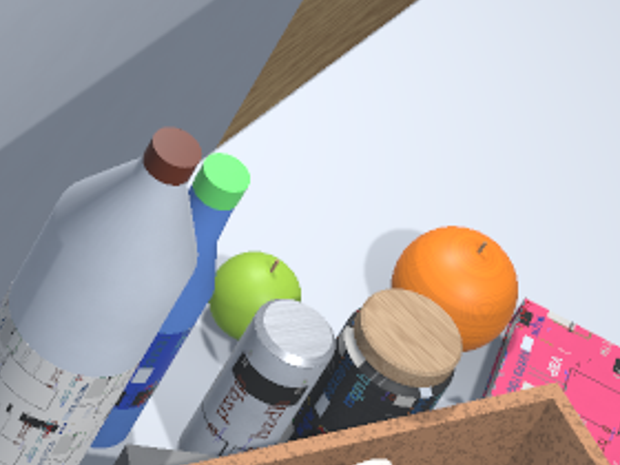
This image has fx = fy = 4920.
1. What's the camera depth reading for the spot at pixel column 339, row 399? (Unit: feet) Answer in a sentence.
I'd say 9.9ft.
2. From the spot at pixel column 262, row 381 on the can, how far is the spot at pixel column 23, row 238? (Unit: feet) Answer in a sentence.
My estimate is 2.9ft.
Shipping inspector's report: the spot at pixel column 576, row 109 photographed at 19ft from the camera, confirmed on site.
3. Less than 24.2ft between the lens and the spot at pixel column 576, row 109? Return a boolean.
true
